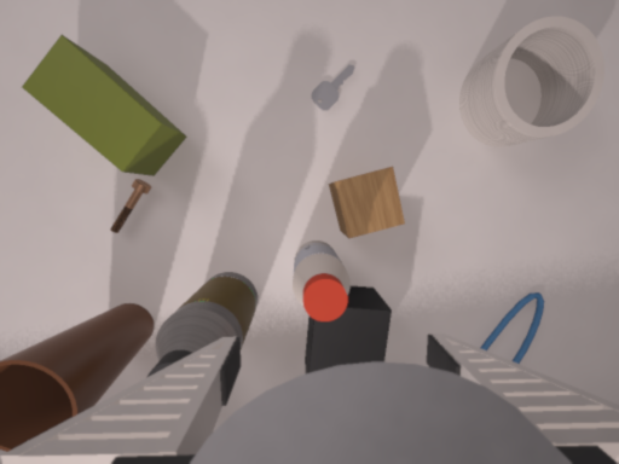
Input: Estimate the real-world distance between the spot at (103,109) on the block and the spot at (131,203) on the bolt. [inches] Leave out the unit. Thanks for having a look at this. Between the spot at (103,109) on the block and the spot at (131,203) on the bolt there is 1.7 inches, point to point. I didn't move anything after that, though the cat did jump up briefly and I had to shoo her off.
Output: 1.7
